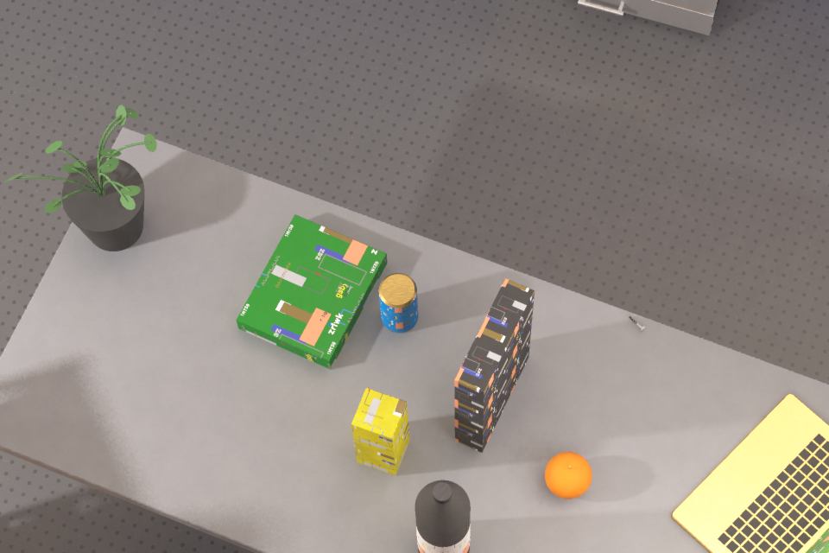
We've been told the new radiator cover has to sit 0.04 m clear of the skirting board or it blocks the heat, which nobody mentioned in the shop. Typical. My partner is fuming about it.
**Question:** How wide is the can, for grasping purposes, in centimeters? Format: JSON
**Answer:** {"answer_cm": 6}

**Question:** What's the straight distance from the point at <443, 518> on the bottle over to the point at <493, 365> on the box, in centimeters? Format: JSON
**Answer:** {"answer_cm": 26}

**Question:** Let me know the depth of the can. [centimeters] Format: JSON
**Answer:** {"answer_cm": 331}

